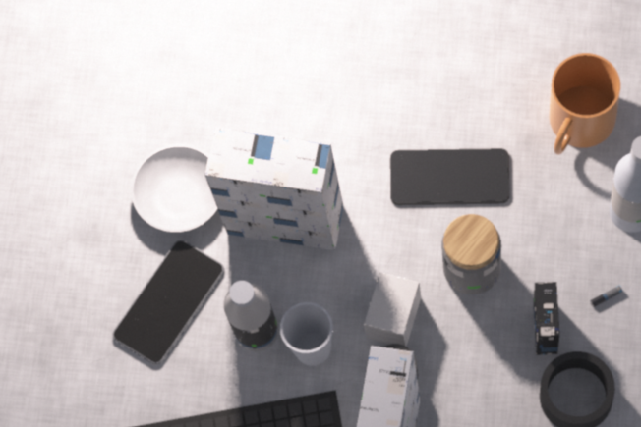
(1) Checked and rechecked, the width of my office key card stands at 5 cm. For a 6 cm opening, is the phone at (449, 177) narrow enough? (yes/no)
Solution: no
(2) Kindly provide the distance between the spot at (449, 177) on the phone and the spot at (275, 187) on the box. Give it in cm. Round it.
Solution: about 31 cm
